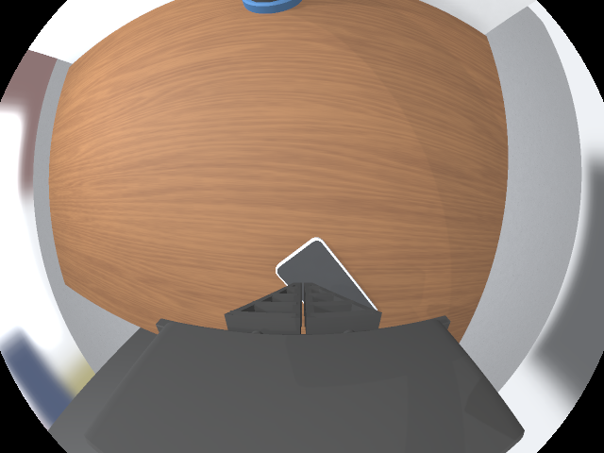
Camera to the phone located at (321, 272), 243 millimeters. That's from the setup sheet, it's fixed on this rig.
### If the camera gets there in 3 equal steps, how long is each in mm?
81

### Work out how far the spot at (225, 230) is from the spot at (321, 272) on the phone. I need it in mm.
131

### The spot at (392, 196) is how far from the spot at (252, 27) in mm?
306

